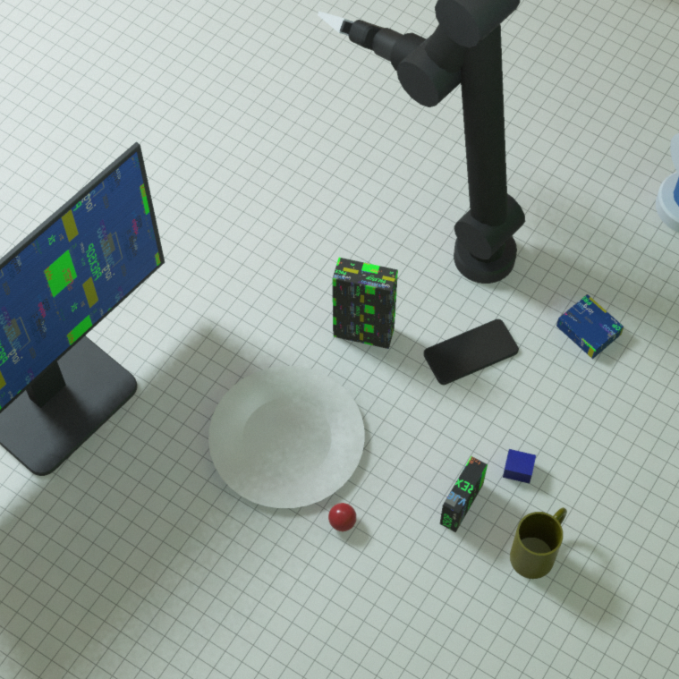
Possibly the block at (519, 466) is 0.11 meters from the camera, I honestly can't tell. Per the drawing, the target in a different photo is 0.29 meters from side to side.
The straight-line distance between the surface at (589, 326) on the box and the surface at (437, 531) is 0.42 meters.
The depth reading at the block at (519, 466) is 2.2 meters.
